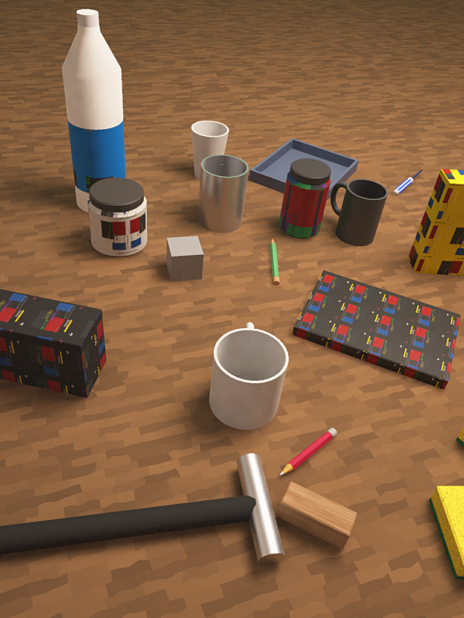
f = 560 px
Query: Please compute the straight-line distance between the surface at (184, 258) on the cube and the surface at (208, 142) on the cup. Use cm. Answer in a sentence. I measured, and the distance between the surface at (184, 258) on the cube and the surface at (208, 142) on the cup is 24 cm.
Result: You said it's 24 cm.
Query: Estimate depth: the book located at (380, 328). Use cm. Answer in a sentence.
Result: That's 61 cm.
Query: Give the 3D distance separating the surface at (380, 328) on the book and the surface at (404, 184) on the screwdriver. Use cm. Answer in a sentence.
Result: It comes to 36 cm.
